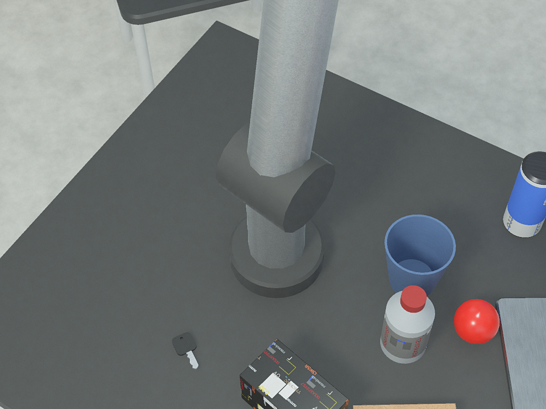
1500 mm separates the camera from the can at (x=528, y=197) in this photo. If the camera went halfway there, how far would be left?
That would be 750 mm.
